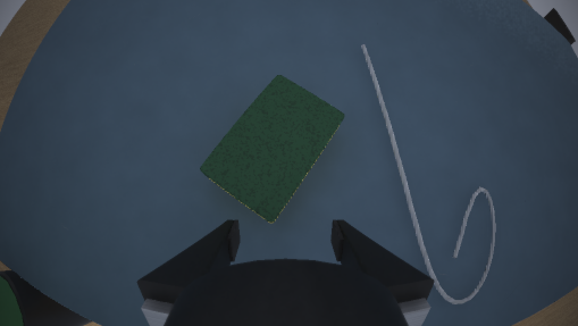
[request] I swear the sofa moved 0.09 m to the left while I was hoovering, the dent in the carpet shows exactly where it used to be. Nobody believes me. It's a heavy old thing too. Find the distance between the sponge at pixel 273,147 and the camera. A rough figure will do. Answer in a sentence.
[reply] In camera coordinates, the sponge at pixel 273,147 has a depth of 0.15 m.
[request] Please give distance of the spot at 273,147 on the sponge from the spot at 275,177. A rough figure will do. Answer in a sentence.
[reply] The Euclidean distance from the spot at 273,147 on the sponge to the spot at 275,177 measures 0.02 m.
